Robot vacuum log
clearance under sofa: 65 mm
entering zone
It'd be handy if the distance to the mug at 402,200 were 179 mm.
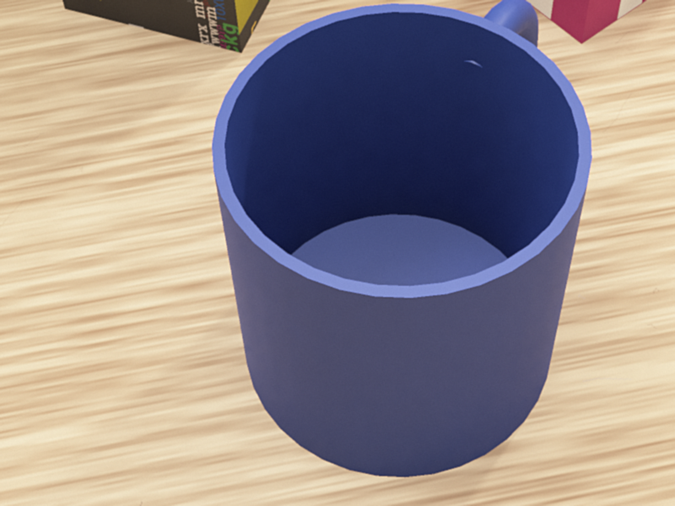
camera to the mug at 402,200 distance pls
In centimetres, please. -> around 39.7 cm
